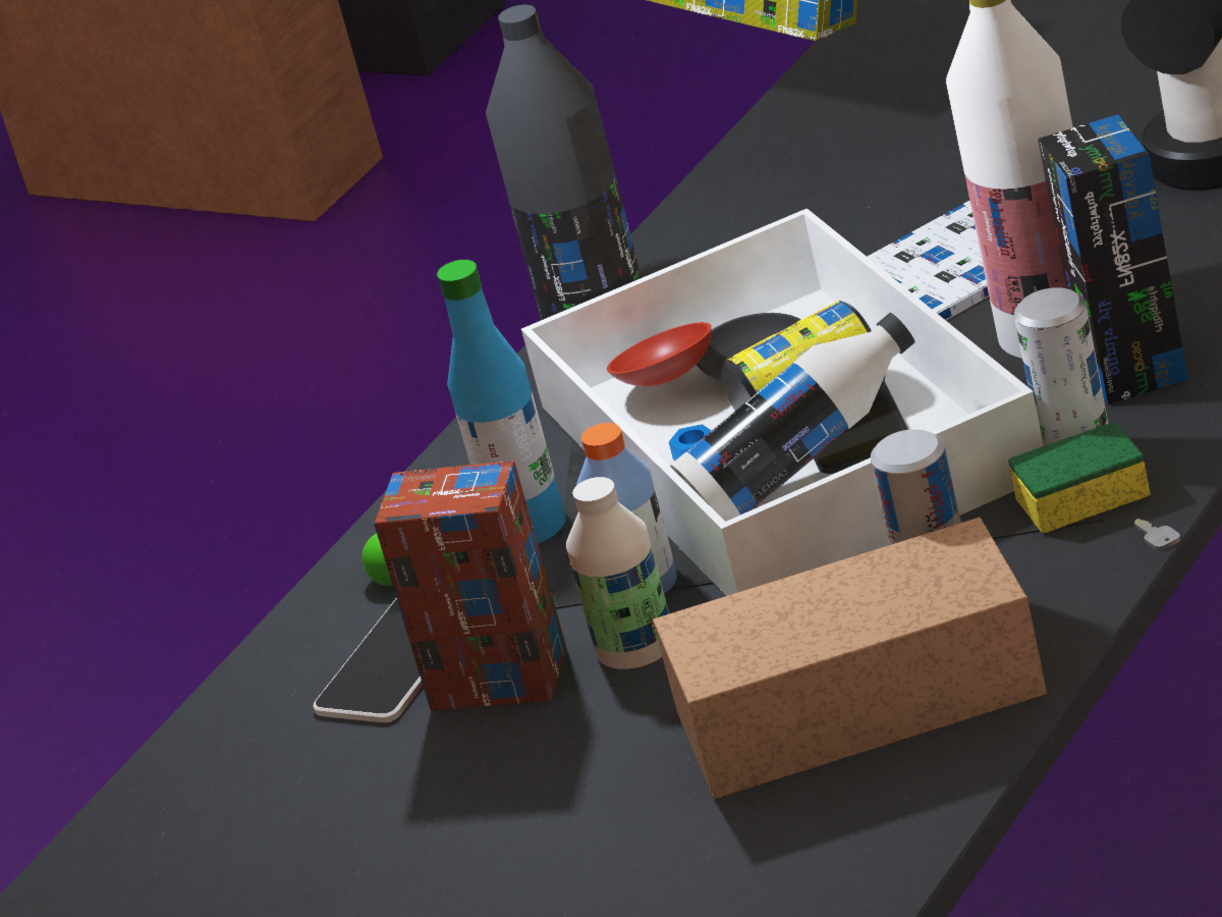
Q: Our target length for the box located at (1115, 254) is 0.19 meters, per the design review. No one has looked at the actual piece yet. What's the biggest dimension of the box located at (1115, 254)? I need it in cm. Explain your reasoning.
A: Distance from the camera ≈ 306.8 cm
Edge pixels: (1088, 123), (1140, 394)
Size in the image = √((1140 - 1088)² + (394 - 123)²) = 276 px
Focal length ≈ 4050 px
Actual size = distance from the camera × size in the image / focal length = 306.8 × 276 / 4050 = 20.9 cm
